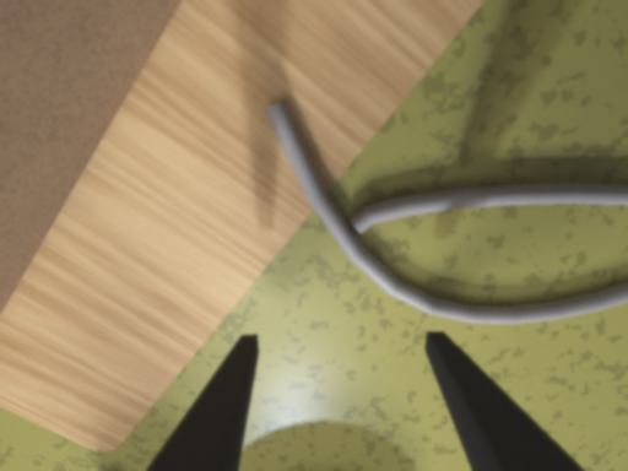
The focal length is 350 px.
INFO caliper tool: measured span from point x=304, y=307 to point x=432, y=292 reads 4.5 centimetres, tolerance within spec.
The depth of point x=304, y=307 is 12.6 centimetres.
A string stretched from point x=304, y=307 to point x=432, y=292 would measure 4.5 centimetres.
